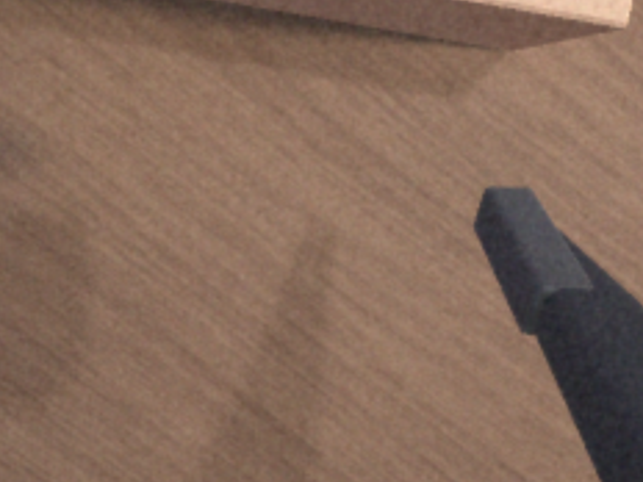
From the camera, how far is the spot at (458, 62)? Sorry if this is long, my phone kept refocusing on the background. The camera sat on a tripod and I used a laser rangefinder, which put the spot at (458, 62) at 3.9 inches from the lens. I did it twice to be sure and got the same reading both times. 3.9 inches
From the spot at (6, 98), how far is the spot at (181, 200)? 1.4 inches
